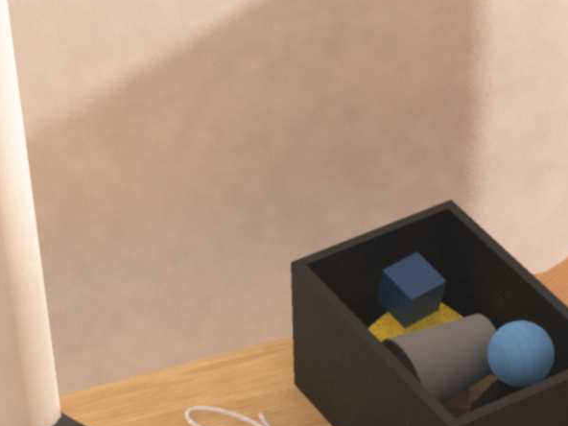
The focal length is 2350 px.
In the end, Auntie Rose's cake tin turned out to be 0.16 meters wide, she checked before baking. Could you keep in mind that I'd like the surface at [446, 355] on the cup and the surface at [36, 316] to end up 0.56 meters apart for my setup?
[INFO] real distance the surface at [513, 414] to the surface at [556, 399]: 0.05 meters.
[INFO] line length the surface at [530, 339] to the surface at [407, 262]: 0.19 meters.
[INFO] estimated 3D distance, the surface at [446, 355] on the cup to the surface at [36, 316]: 0.45 meters.
